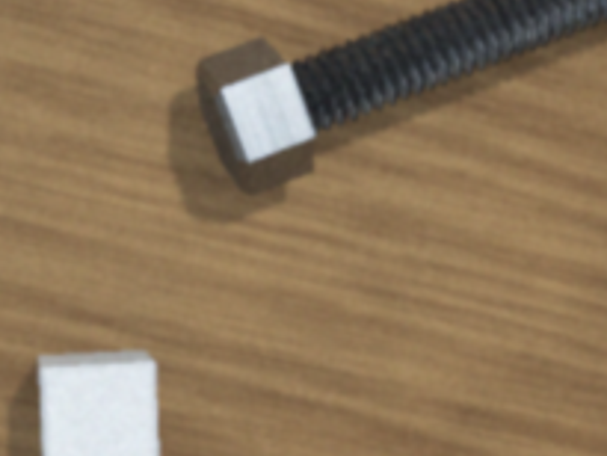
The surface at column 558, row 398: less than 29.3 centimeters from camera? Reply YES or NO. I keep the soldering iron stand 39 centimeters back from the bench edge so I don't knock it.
NO
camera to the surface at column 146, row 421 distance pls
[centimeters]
30.9 centimeters
